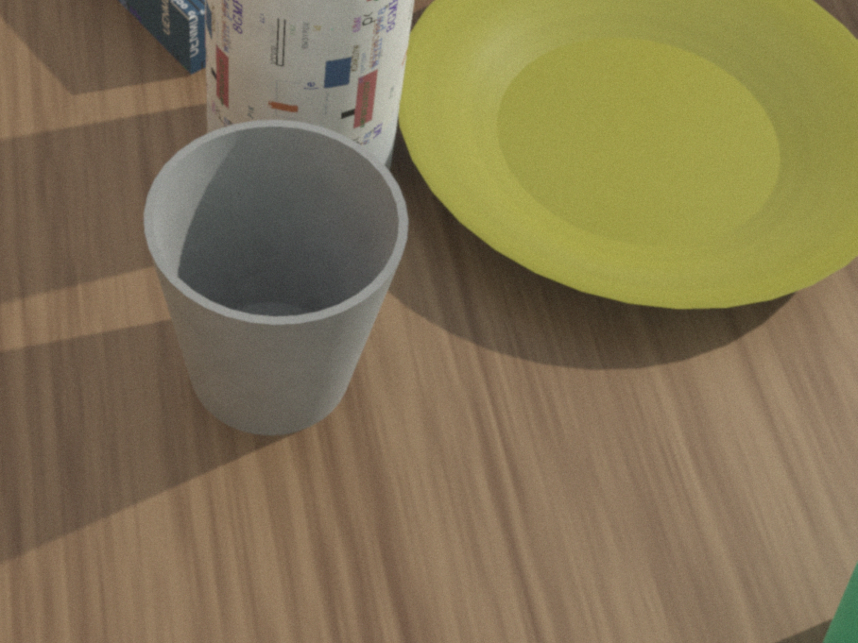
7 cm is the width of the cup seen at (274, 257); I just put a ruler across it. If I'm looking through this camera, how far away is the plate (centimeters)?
53 cm

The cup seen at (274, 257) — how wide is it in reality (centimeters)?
7 cm

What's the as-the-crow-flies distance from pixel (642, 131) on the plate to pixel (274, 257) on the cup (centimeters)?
15.6 cm

